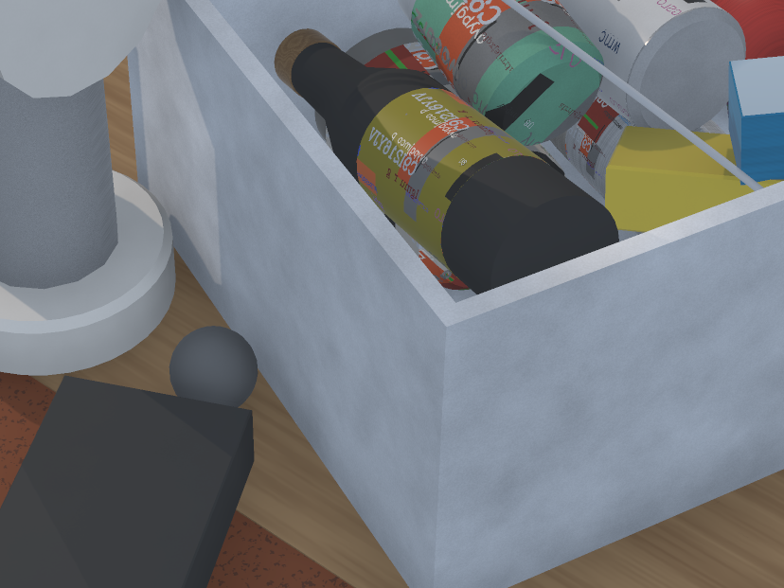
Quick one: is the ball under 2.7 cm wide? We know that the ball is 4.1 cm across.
No.
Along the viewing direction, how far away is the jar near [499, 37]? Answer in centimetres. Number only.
96.4
